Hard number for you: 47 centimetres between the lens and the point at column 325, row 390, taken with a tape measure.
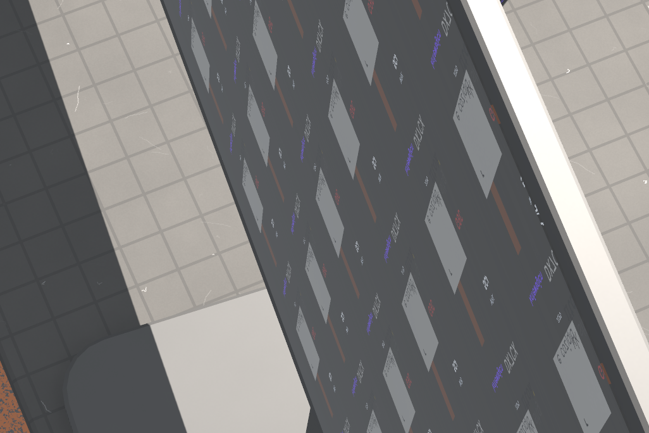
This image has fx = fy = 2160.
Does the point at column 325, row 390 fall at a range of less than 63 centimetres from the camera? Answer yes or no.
yes
